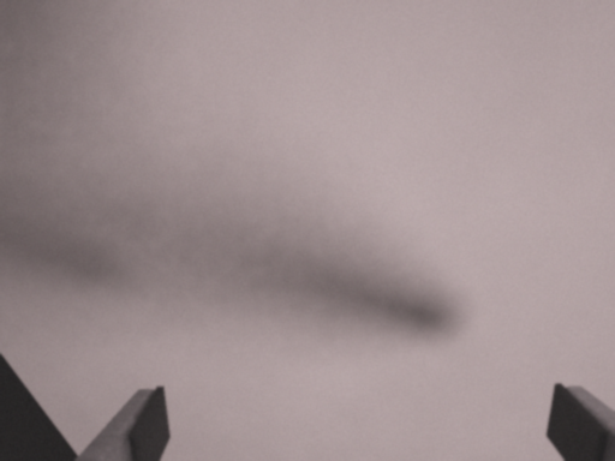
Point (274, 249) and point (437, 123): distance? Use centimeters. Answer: It comes to 6.4 centimeters.
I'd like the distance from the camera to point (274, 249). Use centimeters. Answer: Point (274, 249) sits about 13.3 centimeters away.
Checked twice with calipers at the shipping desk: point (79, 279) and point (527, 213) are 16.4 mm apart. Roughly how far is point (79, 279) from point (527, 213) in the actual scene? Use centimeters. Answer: About 16.4 centimeters, going by the photo. Is 16.4 mm a typo?
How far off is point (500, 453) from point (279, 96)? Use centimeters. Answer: That's roughly 15.4 centimeters.
